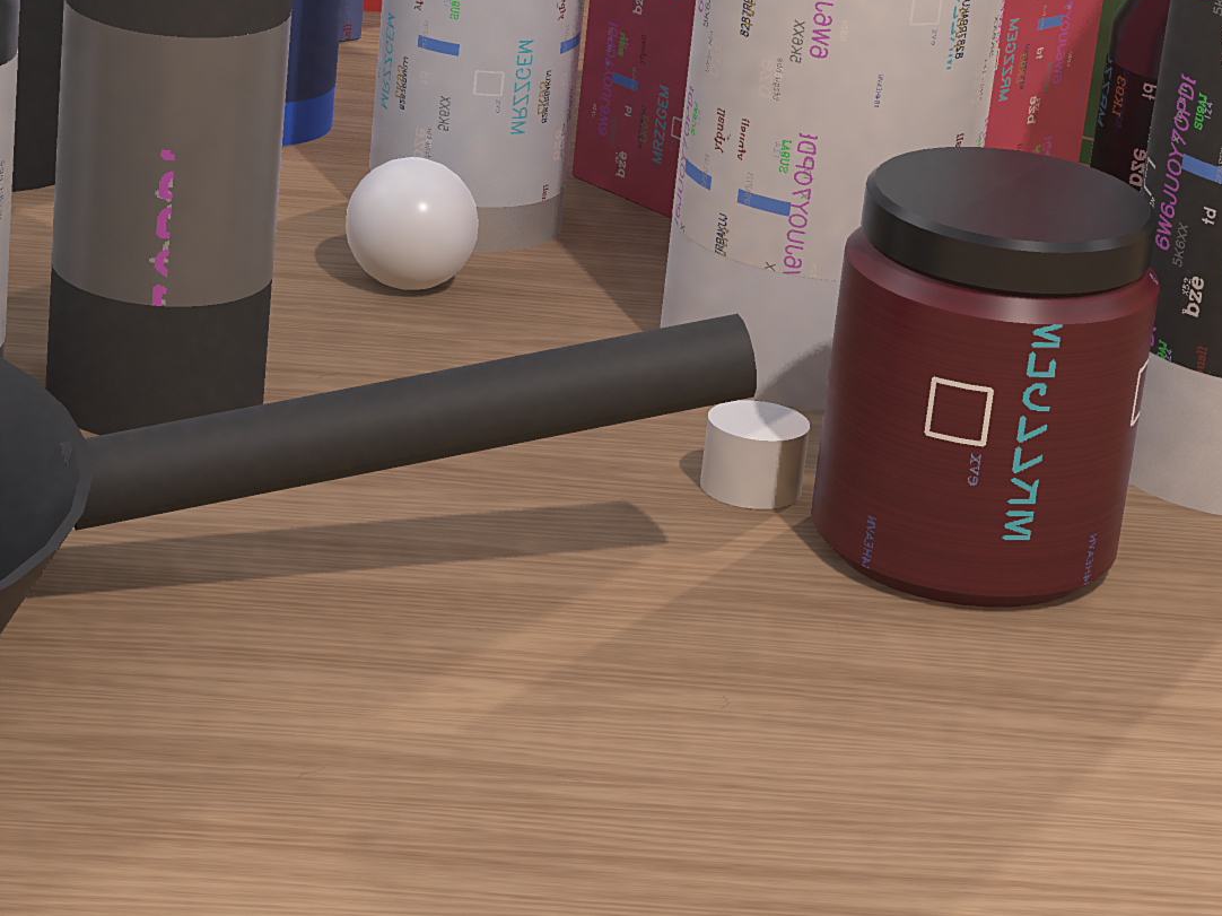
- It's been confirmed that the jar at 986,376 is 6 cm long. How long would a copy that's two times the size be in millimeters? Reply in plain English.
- It works out to 120 mm.
